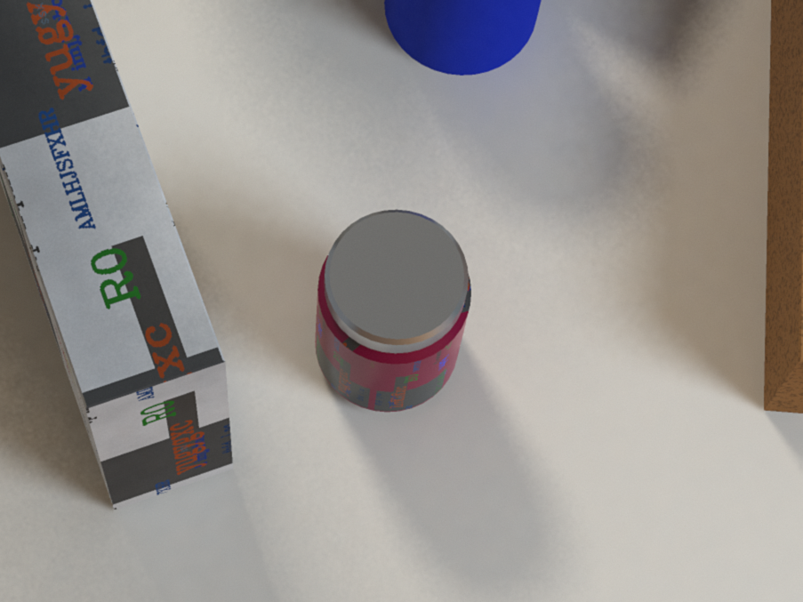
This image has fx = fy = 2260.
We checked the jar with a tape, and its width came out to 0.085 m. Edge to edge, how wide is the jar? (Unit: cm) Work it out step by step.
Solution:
True size = 8.5 cm (your figure)
Answer: 8.5 cm
